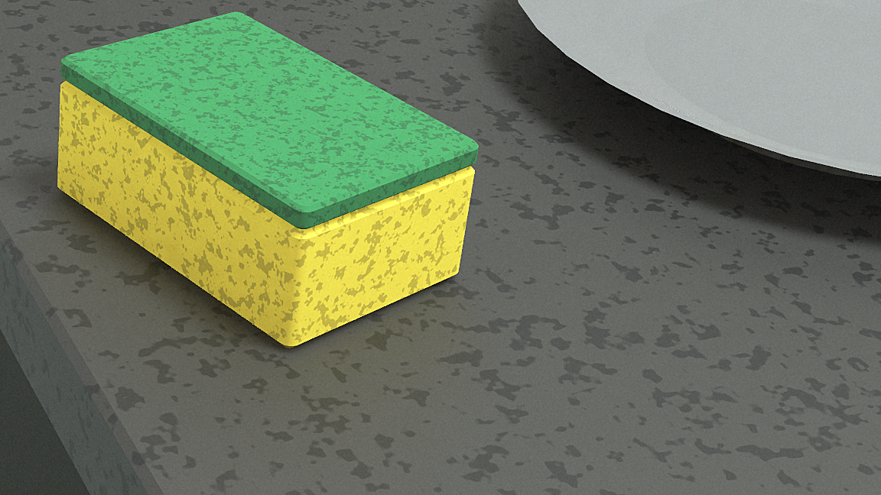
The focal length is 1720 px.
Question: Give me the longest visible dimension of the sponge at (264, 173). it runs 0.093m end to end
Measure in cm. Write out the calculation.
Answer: True span = 9.3 cm (your figure)
So the length is 9.3 cm.
